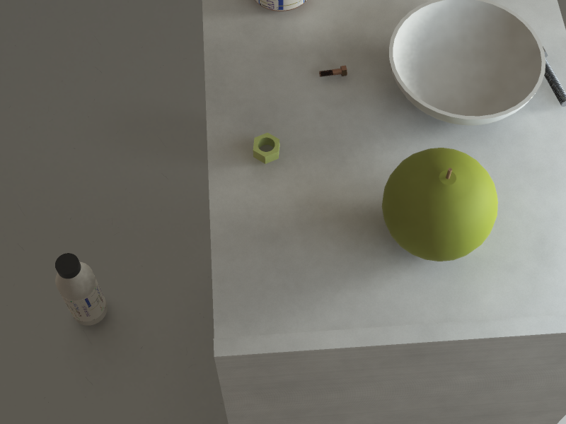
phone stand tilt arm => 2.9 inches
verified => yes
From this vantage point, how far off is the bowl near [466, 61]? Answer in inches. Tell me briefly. Roughly 28.4 inches.
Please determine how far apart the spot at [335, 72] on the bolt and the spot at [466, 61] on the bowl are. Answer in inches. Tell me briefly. approx 4.2 inches
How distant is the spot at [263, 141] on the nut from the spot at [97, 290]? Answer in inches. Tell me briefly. About 22.9 inches apart.
